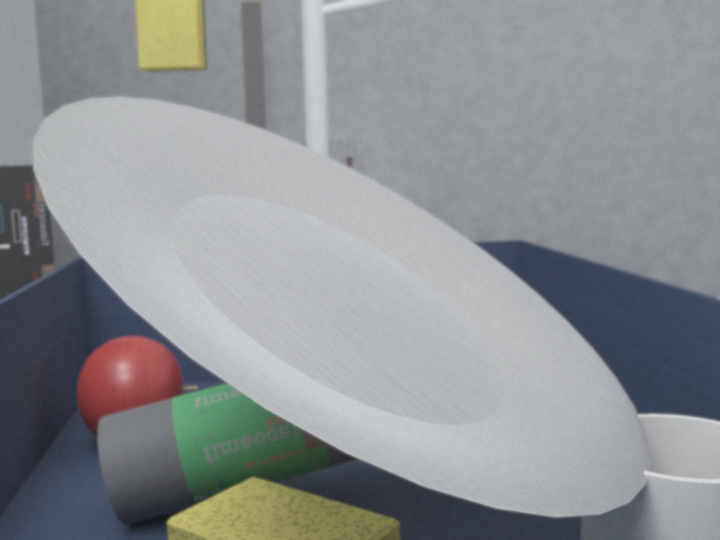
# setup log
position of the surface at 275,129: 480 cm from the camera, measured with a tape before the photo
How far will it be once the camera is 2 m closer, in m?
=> 2.8 m
